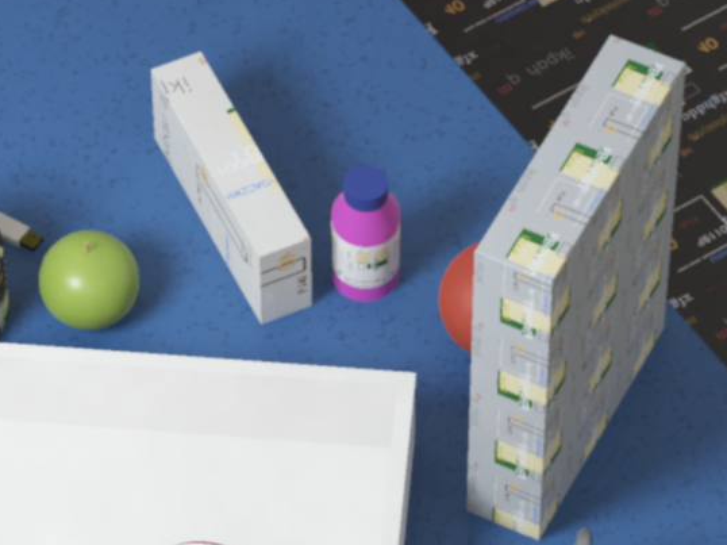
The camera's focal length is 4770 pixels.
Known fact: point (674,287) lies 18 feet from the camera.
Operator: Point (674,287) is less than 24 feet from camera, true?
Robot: yes
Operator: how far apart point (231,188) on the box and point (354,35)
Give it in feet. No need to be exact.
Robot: 1 foot
